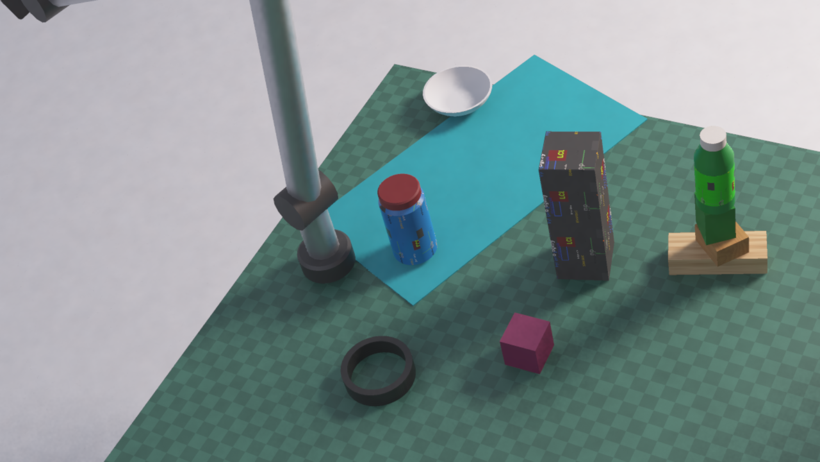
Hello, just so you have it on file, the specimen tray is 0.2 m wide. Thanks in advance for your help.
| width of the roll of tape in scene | 0.09 m. |
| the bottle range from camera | 1.6 m. |
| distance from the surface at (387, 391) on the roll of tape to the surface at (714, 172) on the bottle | 0.48 m. |
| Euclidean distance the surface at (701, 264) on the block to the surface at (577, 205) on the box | 0.19 m. |
